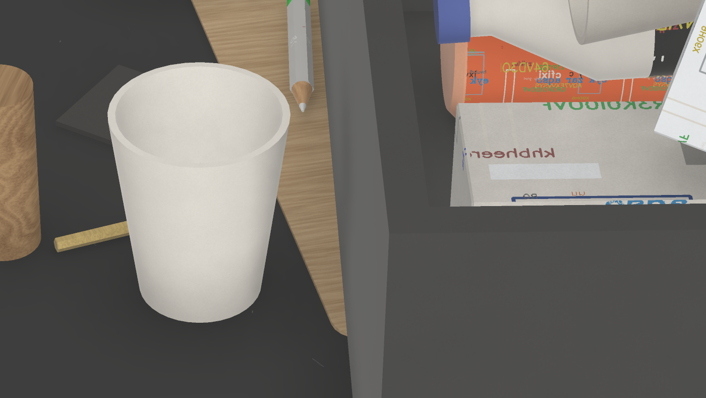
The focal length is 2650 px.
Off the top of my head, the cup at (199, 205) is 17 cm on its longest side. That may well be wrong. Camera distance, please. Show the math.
True size ≈ 10.3 cm
Edge pixels: (164, 315), (207, 63)
Size in pixels = √((207 - 164)² + (315 - 63)²) = 256 px
Depth = focal length × true size / size in pixels = 2650 × 10.3 / 256 = 106.6 cm
